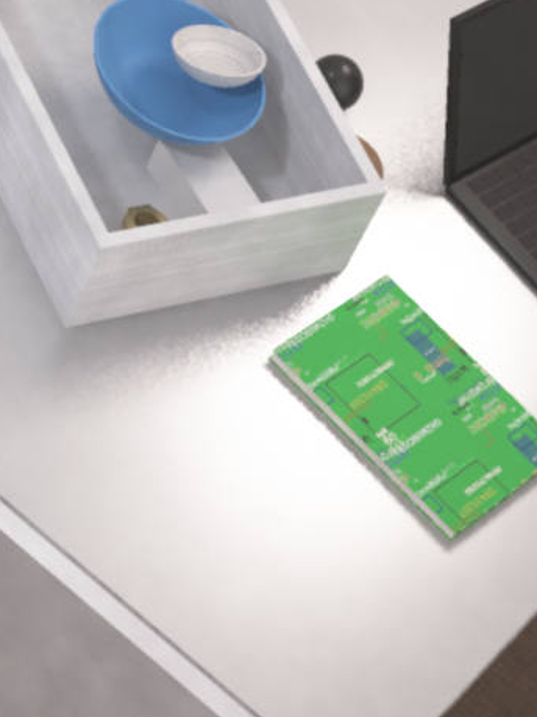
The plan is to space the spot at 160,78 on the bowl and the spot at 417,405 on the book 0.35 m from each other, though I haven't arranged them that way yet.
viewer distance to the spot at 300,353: 3.31 m
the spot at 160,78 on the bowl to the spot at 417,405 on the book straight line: 0.4 m
